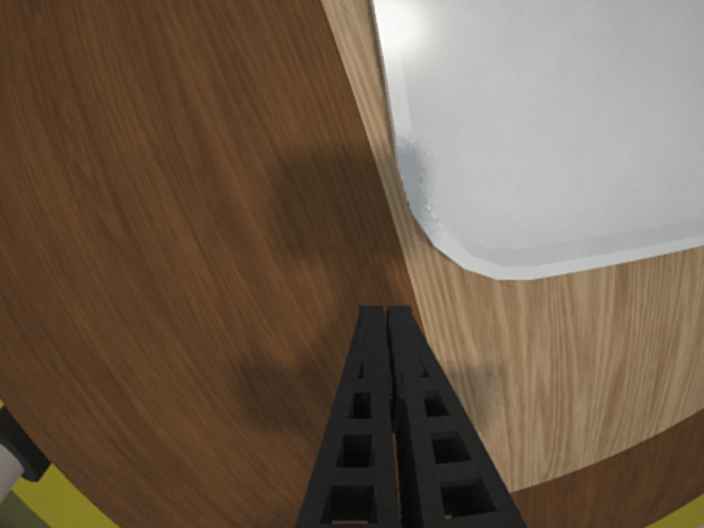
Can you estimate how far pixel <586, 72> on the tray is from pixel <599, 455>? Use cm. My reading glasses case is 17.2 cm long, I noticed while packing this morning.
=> around 26.1 cm
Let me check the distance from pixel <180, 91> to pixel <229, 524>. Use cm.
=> around 34 cm
